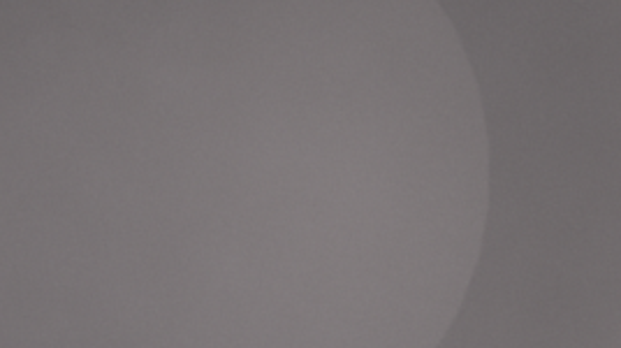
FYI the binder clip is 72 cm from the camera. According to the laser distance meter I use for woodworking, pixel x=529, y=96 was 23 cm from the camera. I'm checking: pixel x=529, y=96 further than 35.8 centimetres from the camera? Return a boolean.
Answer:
False
